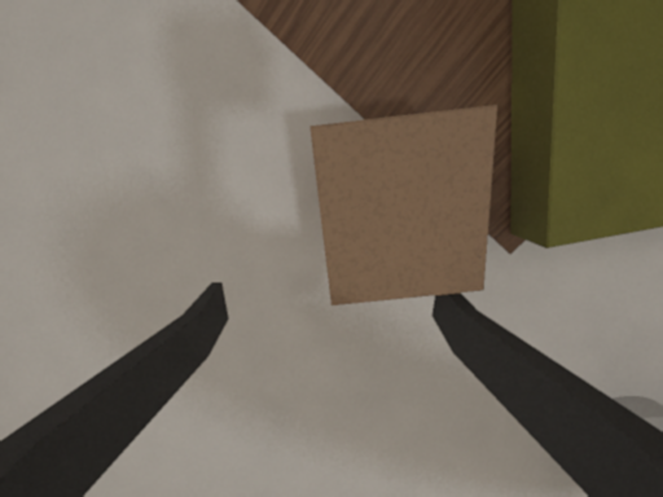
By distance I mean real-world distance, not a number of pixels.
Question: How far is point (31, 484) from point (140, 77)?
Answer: 6.6 in

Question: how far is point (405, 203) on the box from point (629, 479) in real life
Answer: 3.4 in

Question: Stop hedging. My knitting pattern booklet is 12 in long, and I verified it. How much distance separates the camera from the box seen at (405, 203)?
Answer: 3.8 in

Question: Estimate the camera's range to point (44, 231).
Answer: 6.6 in

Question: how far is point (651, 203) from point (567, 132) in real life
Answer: 2.4 in

